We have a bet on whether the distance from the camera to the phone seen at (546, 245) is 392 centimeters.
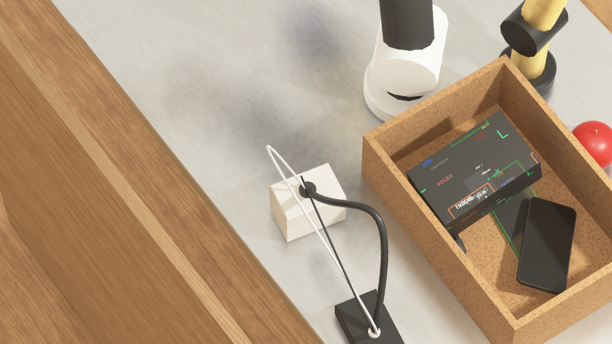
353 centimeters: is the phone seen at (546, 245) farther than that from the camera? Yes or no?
No.

